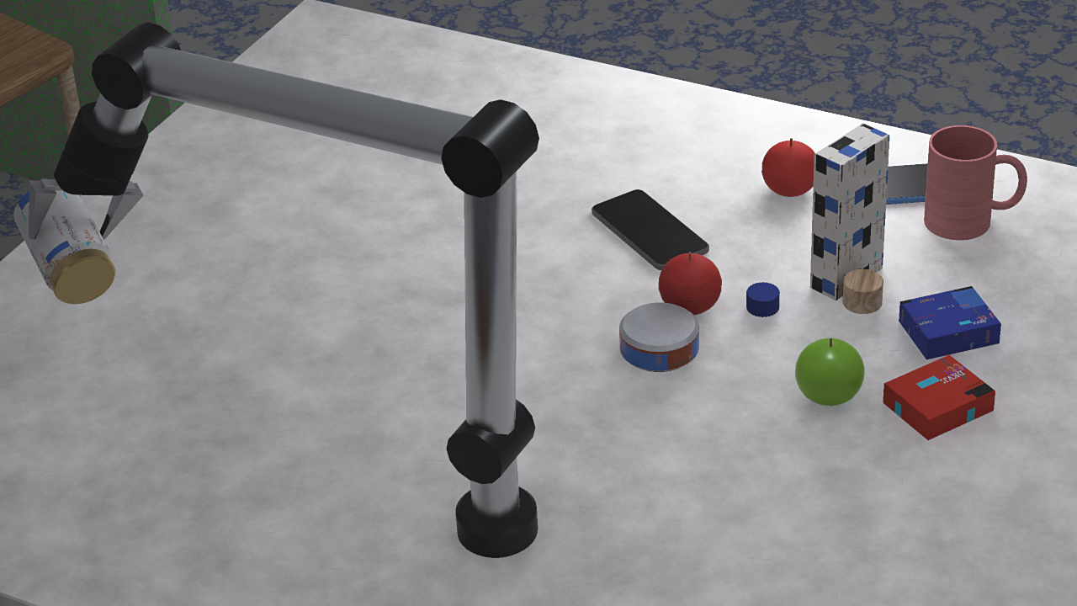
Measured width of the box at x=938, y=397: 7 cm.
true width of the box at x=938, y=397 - 7 cm
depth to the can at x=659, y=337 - 185 cm
